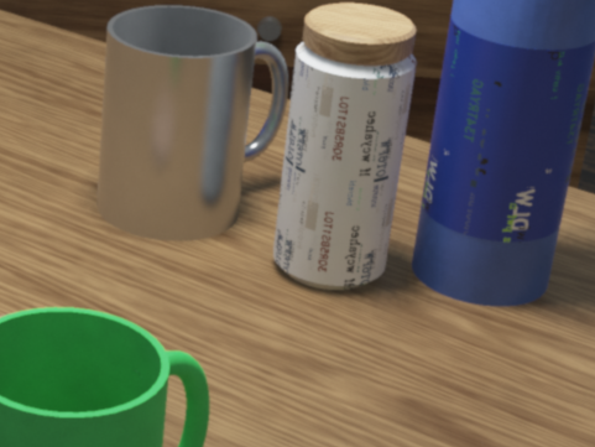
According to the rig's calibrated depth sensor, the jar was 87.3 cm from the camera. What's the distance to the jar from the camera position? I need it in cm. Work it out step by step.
Distance from the camera ≈ 87.3 cm (from the question)
So the depth is 87.3 cm.
